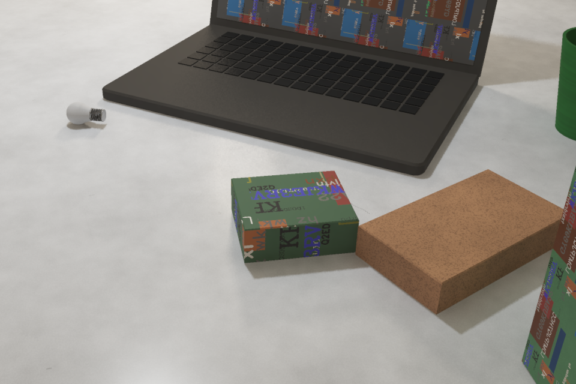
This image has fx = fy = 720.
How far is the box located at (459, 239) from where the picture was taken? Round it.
49 centimeters
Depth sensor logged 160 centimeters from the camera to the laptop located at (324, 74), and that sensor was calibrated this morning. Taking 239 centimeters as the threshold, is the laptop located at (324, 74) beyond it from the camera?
no
